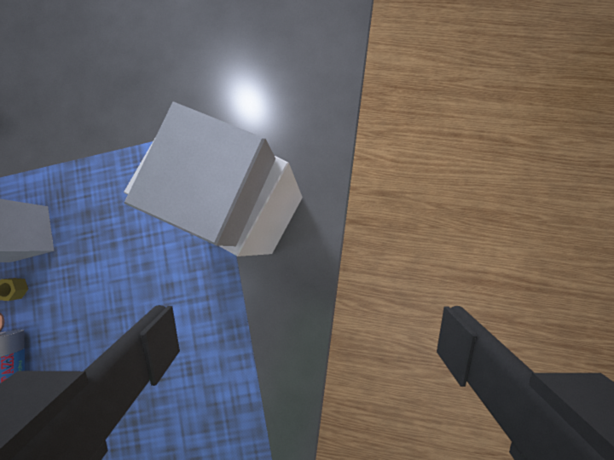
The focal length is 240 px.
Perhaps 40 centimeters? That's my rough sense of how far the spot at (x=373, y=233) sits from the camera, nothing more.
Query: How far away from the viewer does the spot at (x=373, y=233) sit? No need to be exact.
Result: About 98 centimeters from the camera.
